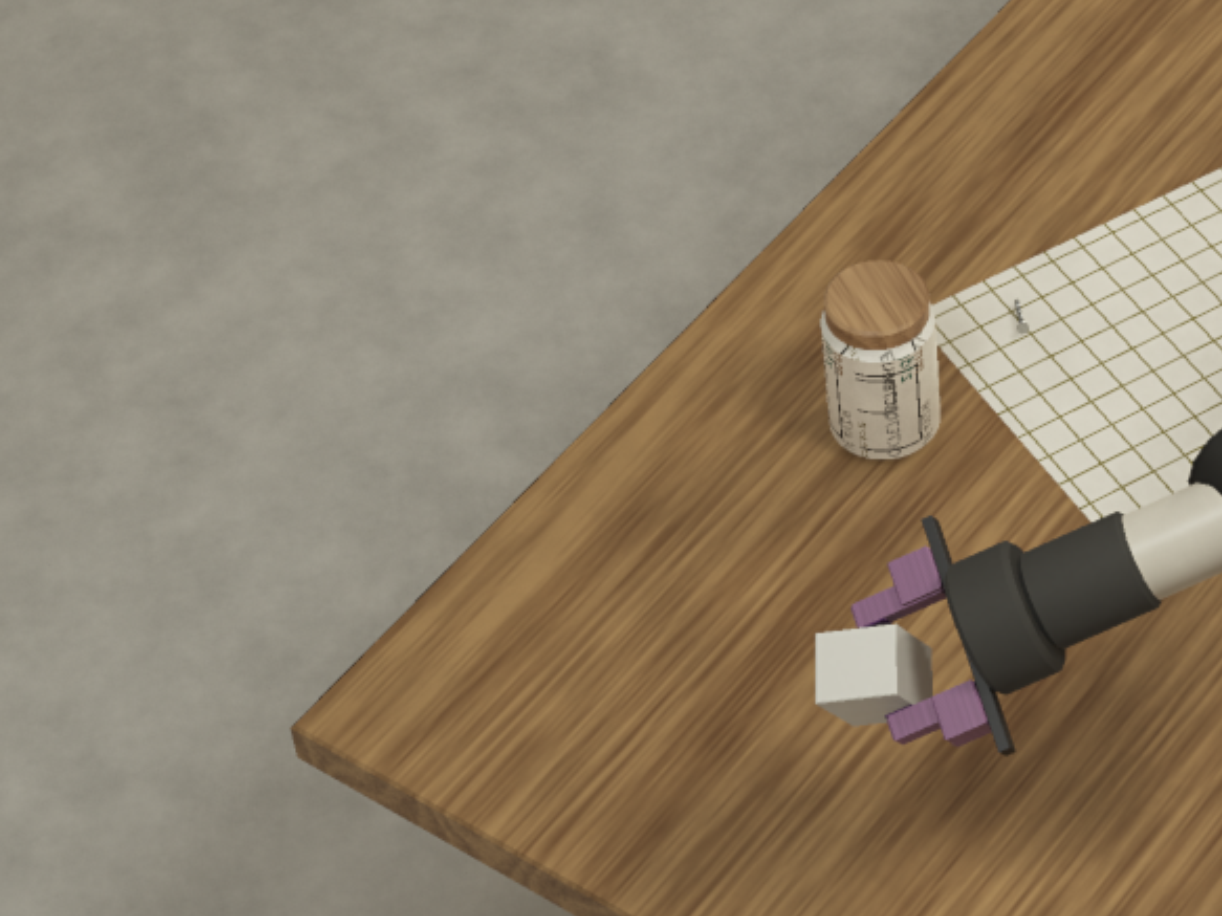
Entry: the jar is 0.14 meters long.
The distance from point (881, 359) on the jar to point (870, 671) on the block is 0.38 meters.
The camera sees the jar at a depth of 2.69 meters.
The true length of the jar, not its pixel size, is 0.14 meters.
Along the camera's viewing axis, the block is 2.35 meters out.
